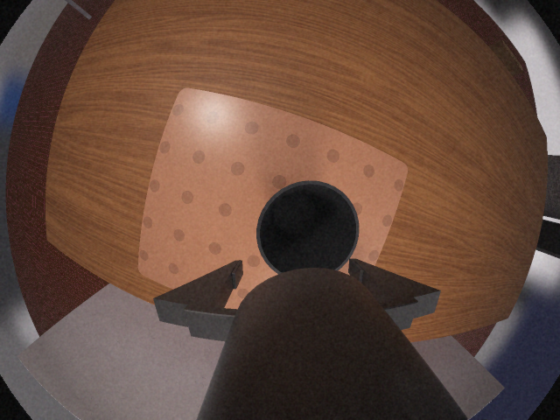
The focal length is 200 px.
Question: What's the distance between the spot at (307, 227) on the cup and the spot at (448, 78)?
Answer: 438 mm

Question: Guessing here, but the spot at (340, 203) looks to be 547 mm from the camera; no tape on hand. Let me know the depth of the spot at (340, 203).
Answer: 180 mm

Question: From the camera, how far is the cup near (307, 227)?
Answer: 277 mm

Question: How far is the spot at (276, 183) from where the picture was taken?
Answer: 270 mm

